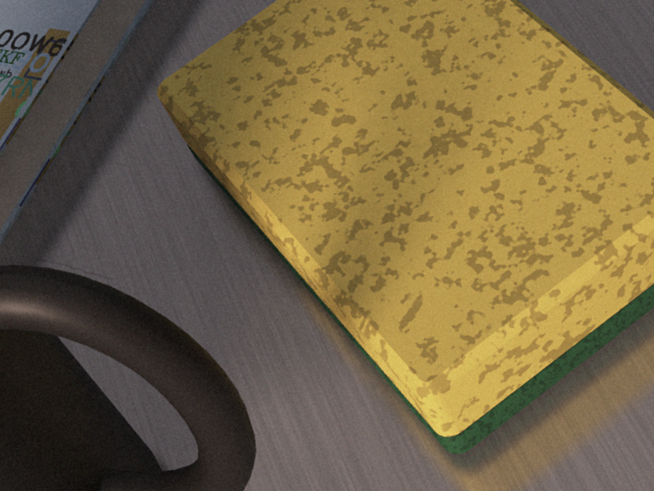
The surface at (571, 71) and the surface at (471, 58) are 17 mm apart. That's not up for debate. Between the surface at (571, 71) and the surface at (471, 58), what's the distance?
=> 17 mm.
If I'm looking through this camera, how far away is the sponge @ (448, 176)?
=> 249 mm.
